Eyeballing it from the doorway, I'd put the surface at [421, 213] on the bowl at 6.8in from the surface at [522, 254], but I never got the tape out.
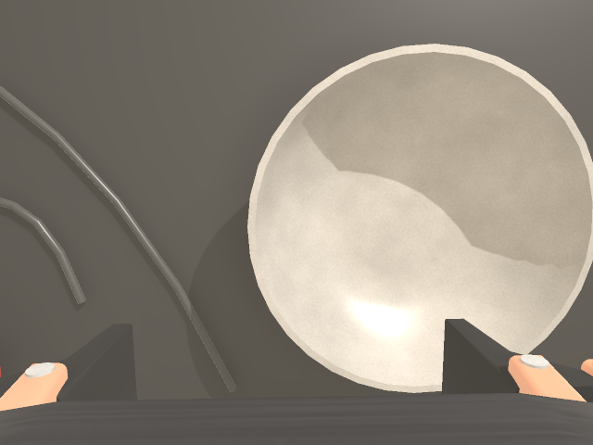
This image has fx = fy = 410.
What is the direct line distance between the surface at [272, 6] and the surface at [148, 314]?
As the crow flies, the surface at [272, 6] to the surface at [148, 314] is 6.5in.
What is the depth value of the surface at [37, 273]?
The scene depth at the surface at [37, 273] is 8.3in.
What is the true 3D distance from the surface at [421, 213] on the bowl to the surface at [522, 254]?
In the real scene, the surface at [421, 213] on the bowl and the surface at [522, 254] are separated by 1.9in, point to point.
